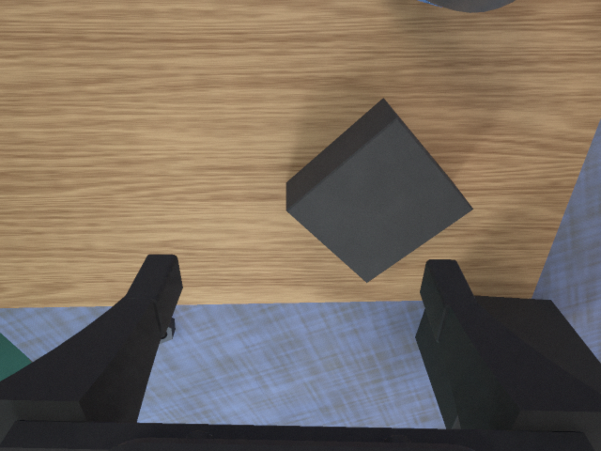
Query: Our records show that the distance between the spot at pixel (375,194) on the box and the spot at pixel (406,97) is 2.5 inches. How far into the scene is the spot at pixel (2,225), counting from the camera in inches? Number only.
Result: 11.6
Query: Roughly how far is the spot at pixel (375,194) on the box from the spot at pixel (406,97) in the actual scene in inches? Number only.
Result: 2.5
